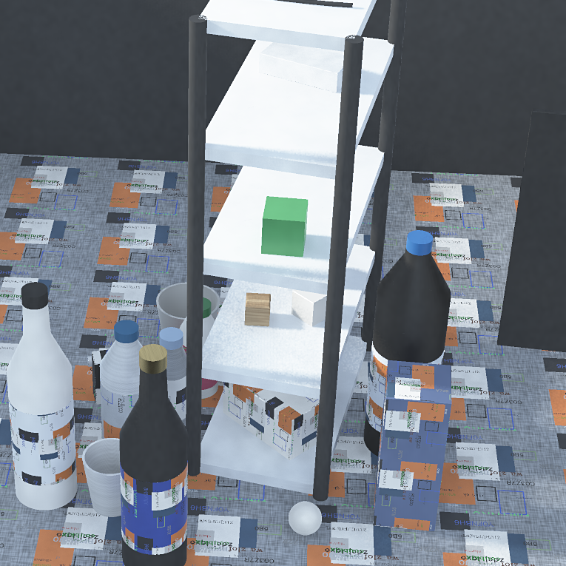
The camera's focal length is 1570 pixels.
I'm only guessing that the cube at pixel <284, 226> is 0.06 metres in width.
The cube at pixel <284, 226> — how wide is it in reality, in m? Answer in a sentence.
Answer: The width across the cube at pixel <284, 226> works out to 0.05 metres.
